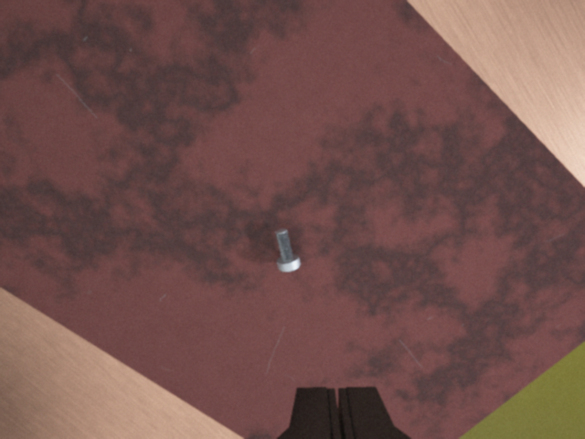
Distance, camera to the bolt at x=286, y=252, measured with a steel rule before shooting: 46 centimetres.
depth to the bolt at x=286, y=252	46 centimetres
